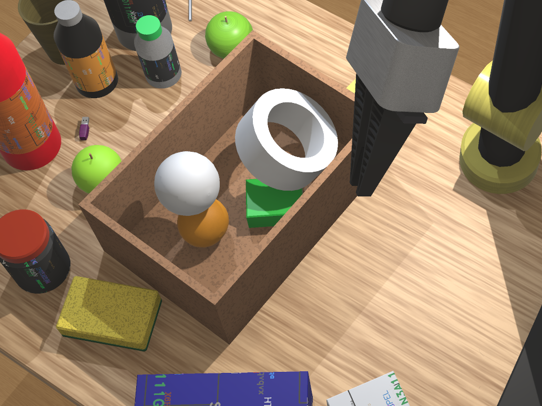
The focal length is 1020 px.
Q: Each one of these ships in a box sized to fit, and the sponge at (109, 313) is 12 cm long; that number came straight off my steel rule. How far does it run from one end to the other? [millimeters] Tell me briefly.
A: It's 120mm long.
